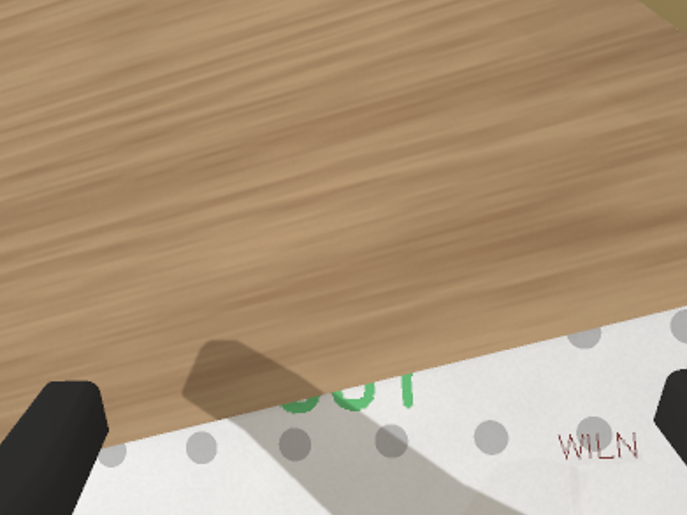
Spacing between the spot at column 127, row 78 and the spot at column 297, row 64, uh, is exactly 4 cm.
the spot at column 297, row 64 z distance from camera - 13 cm
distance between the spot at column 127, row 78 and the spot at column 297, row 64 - 4 cm
